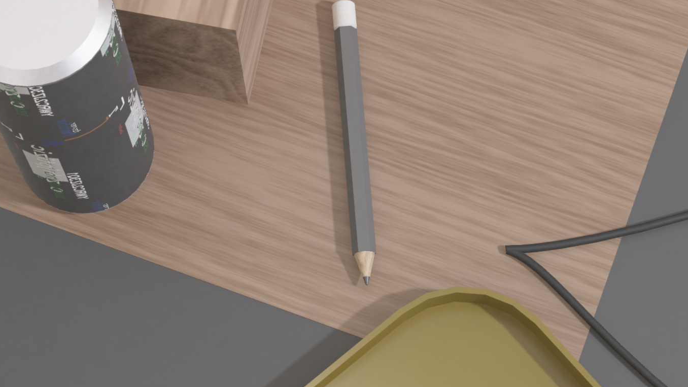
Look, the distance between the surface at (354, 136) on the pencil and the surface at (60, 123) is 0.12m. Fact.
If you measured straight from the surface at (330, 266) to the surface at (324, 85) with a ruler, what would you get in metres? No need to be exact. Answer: About 0.07m.
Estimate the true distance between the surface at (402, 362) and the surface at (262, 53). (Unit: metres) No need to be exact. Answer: About 0.12m.
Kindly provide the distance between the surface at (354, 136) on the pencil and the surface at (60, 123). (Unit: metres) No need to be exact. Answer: 0.12m.
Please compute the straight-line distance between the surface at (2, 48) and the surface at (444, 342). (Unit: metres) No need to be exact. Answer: About 0.18m.
